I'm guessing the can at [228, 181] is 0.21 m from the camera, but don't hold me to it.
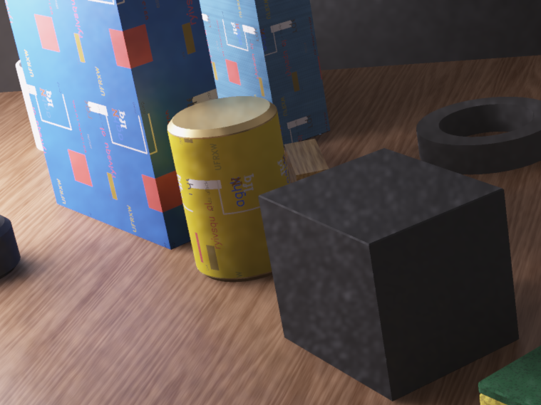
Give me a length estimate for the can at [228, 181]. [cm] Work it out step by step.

Distance ≈ 89.1 cm
Endpoints: (218, 99), (254, 279)
Apparent span = √((254 - 218)² + (279 - 99)²) = 184 px
Focal length ≈ 1320 px
Real span = distance × apparent span / focal length = 89.1 × 184 / 1320 = 12.4 cm
